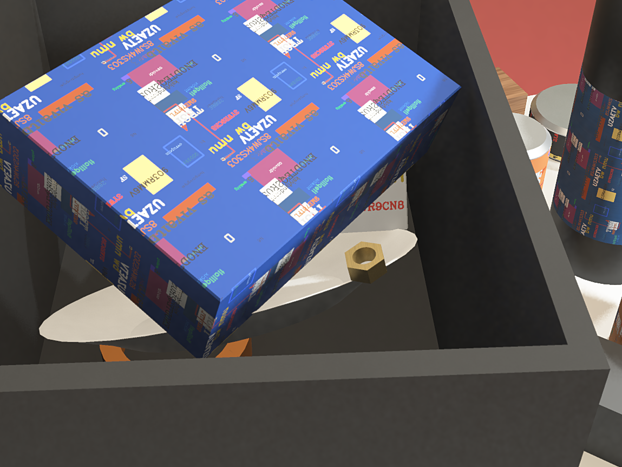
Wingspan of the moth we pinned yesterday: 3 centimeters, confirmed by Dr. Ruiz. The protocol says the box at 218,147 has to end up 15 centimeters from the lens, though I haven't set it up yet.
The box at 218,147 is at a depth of 43.8 centimeters.
